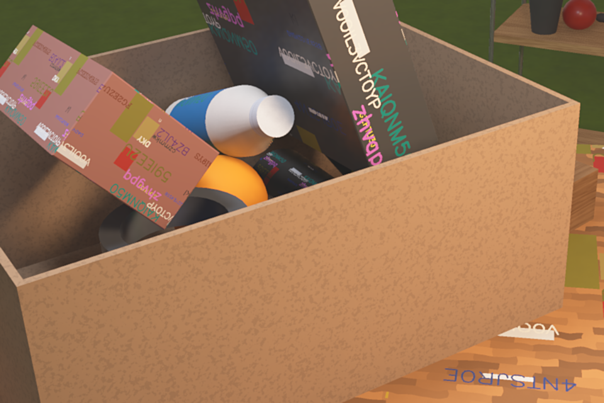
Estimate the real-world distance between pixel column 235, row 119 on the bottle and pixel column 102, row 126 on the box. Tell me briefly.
Somewhere around 136 millimetres.
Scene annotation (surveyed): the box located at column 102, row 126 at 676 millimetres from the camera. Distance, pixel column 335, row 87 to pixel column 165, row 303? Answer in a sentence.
I get 199 millimetres.
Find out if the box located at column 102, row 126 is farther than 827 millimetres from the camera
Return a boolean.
False
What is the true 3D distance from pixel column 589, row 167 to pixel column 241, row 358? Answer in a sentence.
I get 396 millimetres.
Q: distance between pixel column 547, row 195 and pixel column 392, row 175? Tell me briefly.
Straight line: 144 millimetres.
